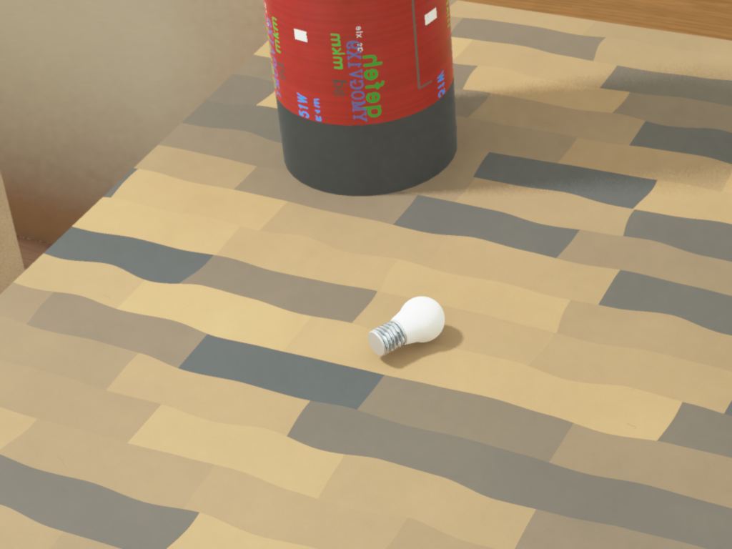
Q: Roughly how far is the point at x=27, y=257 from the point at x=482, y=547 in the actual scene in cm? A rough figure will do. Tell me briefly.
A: Roughly 186 centimetres in a straight line.
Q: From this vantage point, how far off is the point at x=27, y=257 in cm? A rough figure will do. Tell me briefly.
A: Approximately 242 centimetres.
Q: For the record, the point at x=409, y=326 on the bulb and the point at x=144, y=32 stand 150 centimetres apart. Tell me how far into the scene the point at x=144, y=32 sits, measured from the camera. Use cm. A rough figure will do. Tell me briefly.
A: That's 217 centimetres.
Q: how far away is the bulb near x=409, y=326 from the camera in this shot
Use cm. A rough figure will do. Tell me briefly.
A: Depth: 73 centimetres.
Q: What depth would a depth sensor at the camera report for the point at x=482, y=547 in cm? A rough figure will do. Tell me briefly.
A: 64 centimetres from the camera.
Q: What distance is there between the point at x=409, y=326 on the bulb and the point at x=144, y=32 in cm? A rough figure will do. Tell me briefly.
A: 150 centimetres
